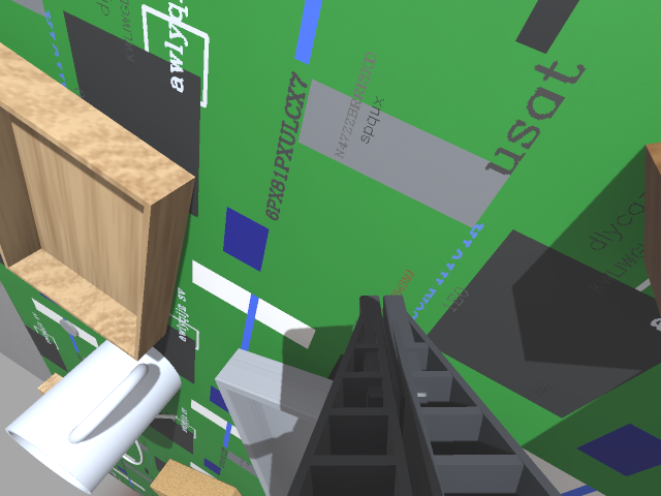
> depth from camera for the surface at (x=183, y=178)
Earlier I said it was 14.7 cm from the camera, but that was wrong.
17.5 cm.
